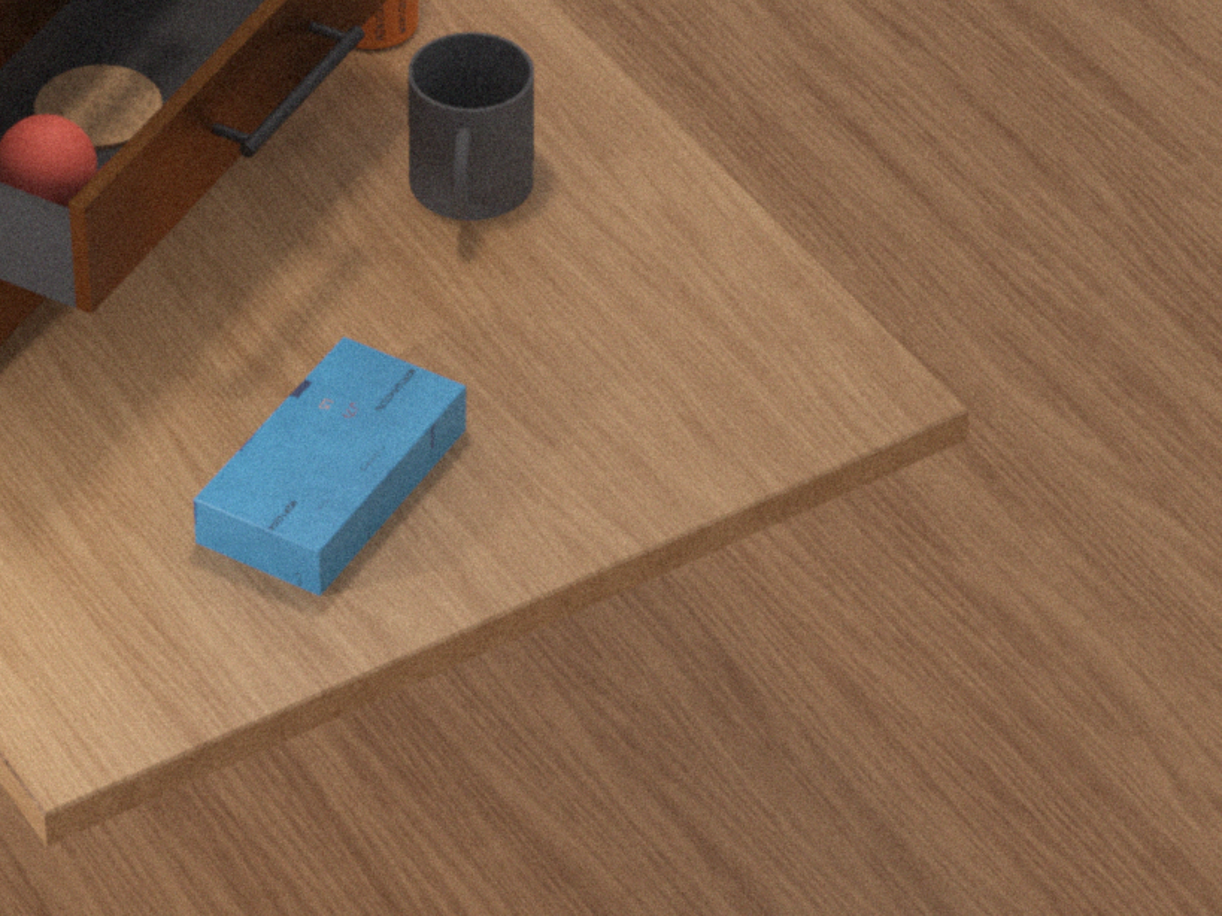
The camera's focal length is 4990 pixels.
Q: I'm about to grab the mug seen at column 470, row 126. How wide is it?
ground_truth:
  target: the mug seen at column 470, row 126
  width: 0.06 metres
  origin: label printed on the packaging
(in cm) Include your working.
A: Actual size ≈ 6.0 cm, as given
So the width is 6.0 cm.
